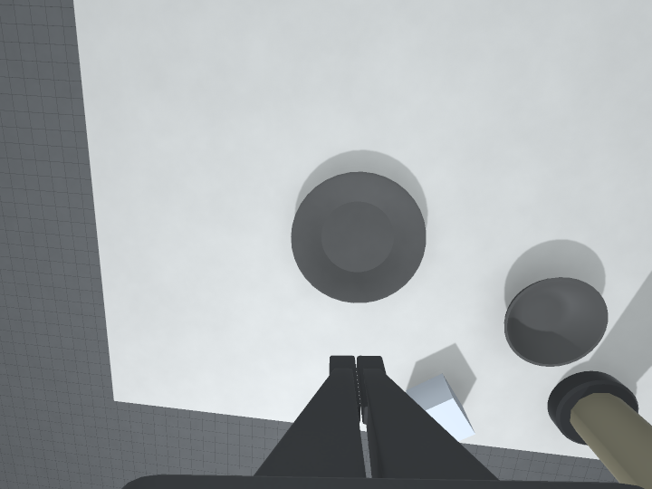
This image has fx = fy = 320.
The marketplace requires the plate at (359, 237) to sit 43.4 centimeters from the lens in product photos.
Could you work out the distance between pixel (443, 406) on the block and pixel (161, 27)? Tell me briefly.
Approximately 50.4 centimeters.

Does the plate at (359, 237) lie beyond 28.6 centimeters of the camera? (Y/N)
Y

